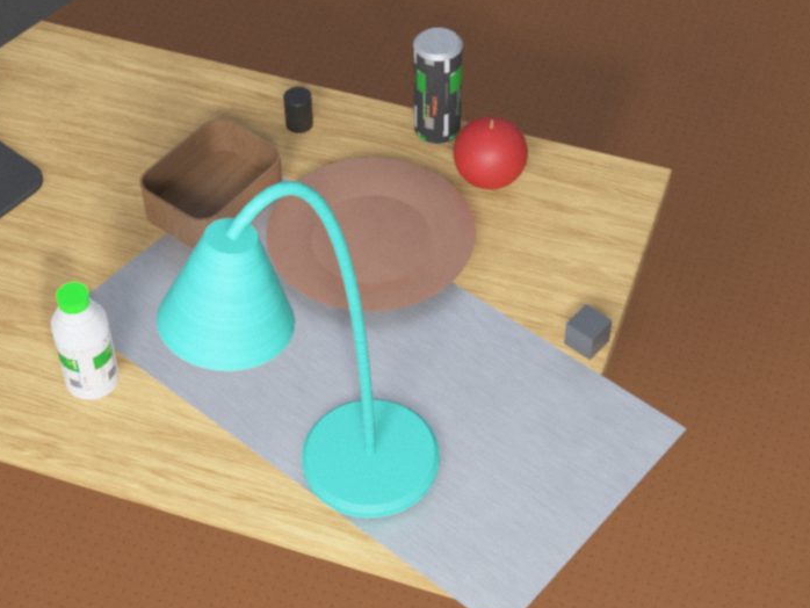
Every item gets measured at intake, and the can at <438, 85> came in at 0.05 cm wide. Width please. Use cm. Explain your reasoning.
0.05 cm can't be right, so I'll go by the picture.
Distance from the camera ~ 182.2 cm
Opposite edges: (414, 85), (461, 85)
Span in pixels = 461 - 414 = 47 px
Focal length ~ 1660 px
Physical span = distance from the camera * span in pixels / focal length = 182.2 * 47 / 1660 = 5.2 cm
